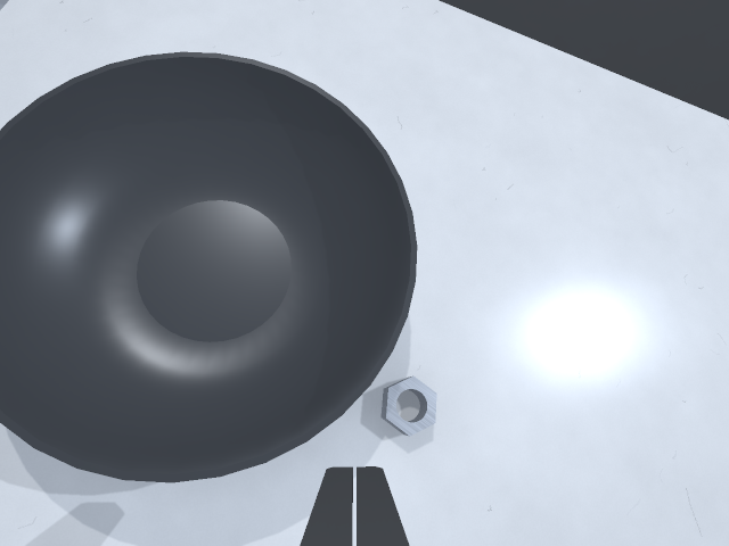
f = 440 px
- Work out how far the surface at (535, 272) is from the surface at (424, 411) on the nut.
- 11 cm
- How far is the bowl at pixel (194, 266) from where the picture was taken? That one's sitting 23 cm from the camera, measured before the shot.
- 23 cm
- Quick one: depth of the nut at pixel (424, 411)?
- 22 cm
